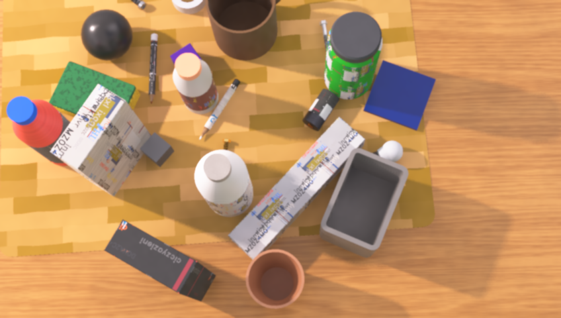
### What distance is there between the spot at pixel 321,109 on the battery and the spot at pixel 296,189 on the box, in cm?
11.2

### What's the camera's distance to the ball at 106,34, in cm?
96.3

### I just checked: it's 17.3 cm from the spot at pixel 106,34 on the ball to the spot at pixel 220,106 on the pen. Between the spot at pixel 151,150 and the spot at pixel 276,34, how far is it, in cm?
23

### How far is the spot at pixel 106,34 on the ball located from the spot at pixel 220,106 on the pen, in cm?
17.3

